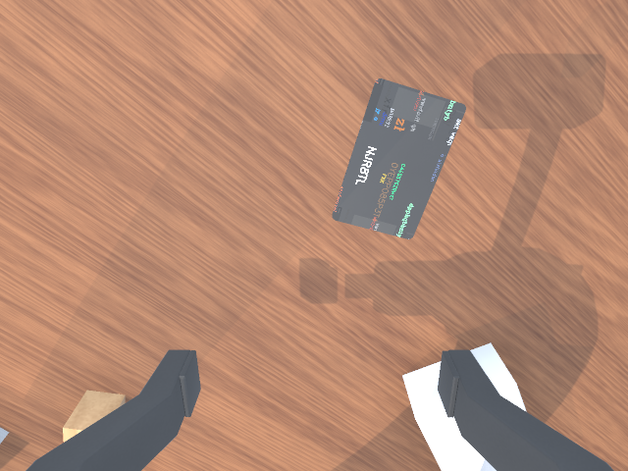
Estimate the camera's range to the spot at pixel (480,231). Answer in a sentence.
That's 0.266 m.
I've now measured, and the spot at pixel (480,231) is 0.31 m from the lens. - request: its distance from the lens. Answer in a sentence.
The depth is 0.31 m.
